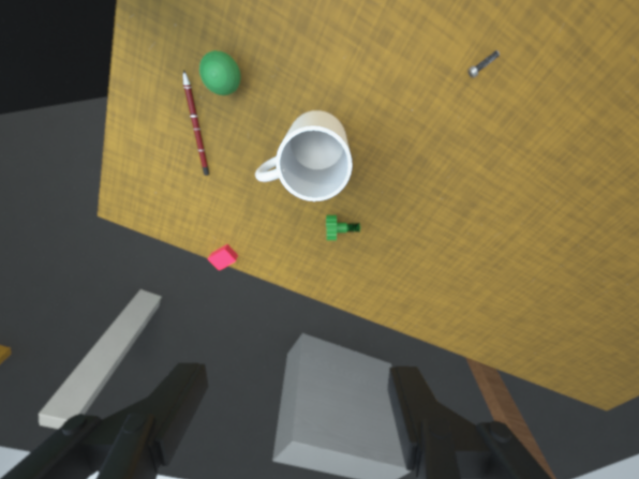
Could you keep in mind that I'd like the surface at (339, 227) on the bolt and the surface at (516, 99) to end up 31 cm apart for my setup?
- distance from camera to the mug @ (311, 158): 38 cm
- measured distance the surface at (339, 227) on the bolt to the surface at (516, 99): 27 cm
